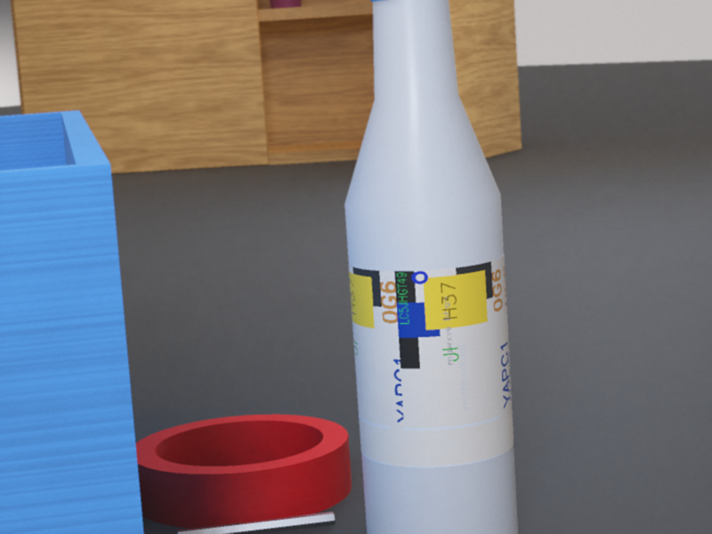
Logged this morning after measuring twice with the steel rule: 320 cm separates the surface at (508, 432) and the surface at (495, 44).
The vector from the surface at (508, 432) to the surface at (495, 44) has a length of 320 cm.
